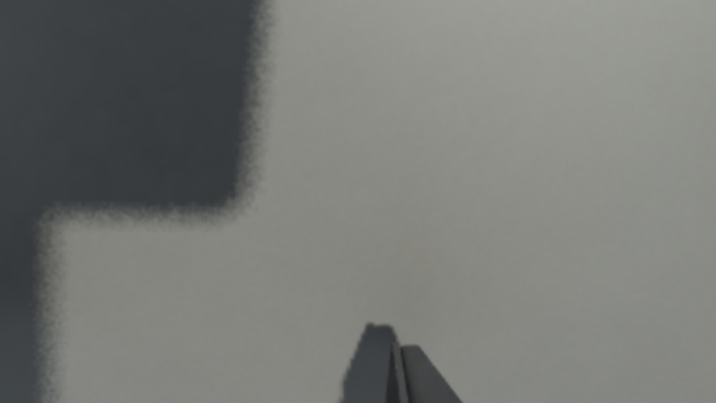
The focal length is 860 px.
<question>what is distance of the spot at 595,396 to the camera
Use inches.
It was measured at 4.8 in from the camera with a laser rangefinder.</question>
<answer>4.8 in</answer>
